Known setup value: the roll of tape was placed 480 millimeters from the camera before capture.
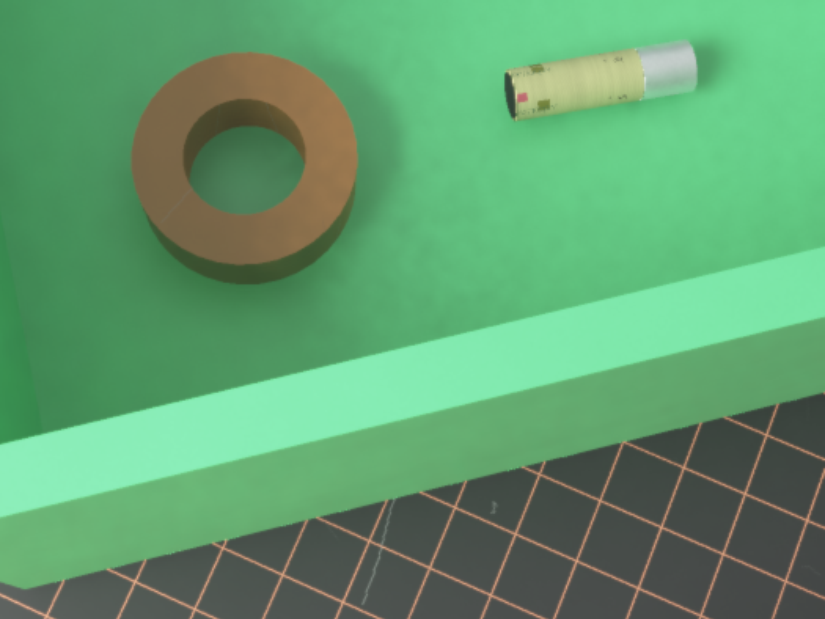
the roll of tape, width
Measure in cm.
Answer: 7.3cm
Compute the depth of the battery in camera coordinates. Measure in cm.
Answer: It's 48.4cm away.
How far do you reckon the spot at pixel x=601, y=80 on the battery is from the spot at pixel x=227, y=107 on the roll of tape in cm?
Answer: Straight line: 12.7cm.
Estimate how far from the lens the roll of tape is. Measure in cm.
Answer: According to the information above, 48cm.
